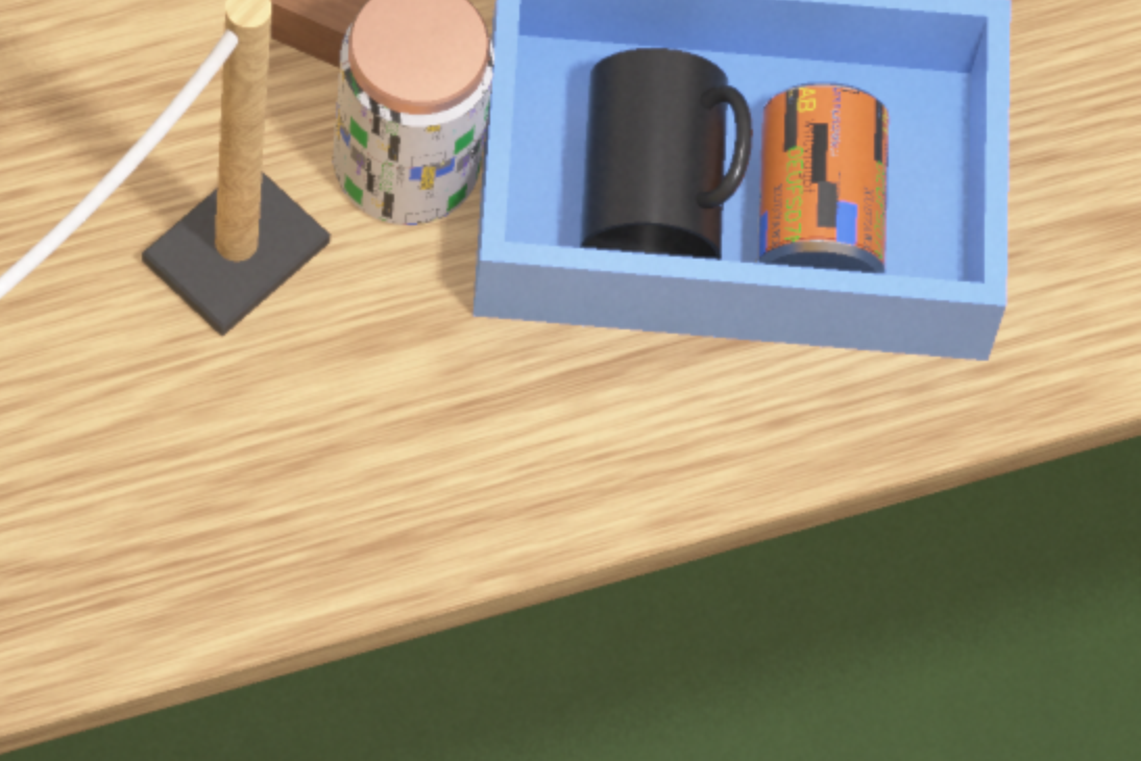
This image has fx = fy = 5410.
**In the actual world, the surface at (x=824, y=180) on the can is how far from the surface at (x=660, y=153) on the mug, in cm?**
10 cm

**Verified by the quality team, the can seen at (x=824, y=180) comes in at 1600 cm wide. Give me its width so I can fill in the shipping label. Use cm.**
Roughly 7 cm. The 1600 cm figure must have the wrong number or unit.

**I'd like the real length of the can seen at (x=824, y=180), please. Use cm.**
11 cm

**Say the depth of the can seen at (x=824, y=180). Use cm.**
312 cm

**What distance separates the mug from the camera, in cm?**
312 cm

